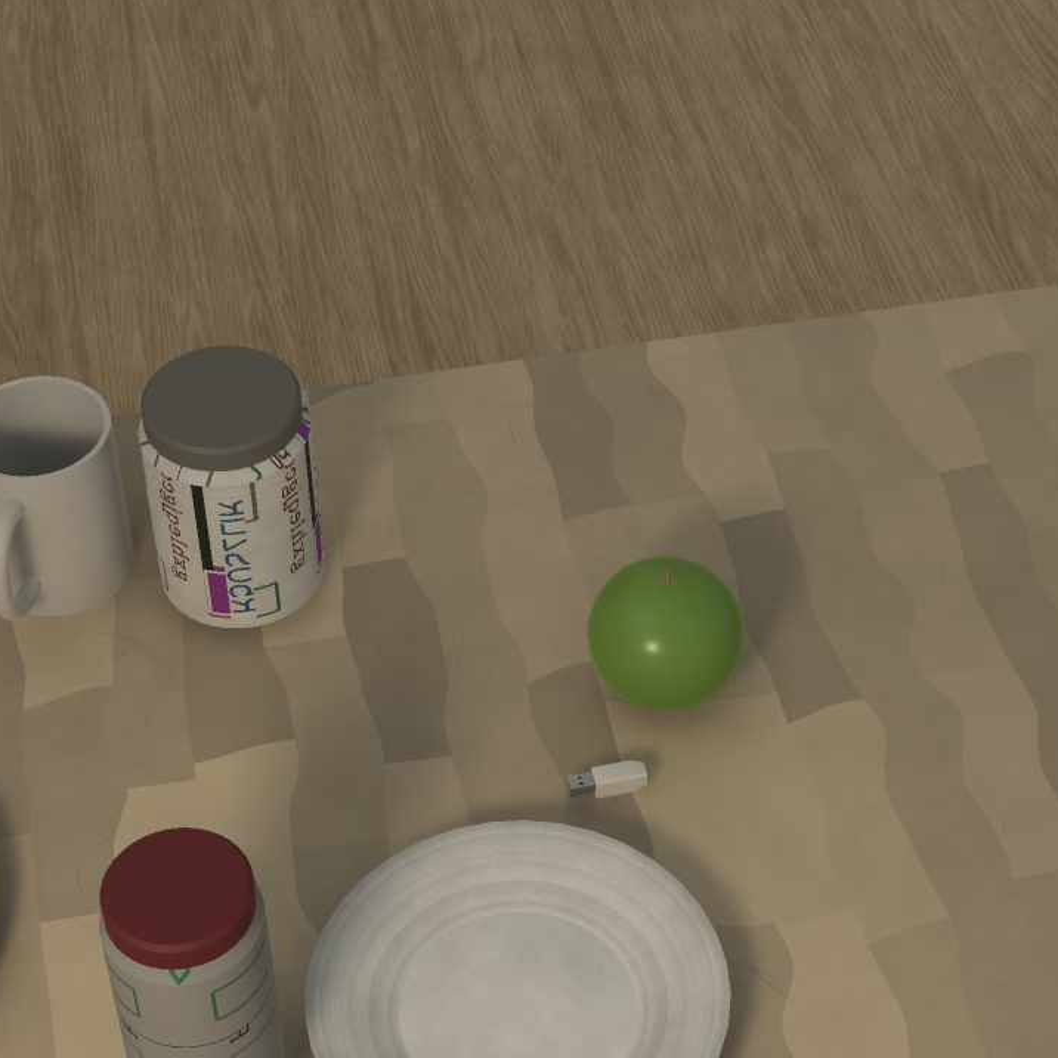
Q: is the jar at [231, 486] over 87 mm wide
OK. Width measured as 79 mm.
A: Nope
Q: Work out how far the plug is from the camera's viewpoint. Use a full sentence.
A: The camera is separated from the plug by 1181 mm.
